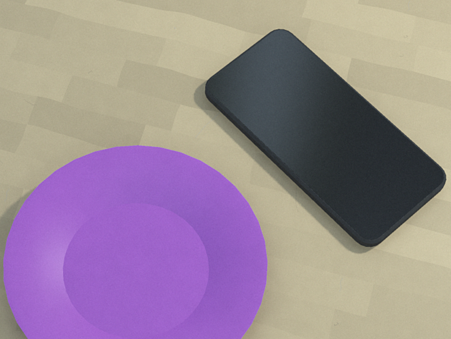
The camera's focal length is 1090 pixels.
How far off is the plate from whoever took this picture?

66.3 cm

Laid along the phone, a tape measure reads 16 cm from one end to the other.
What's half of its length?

8 cm

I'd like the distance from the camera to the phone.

71.2 cm

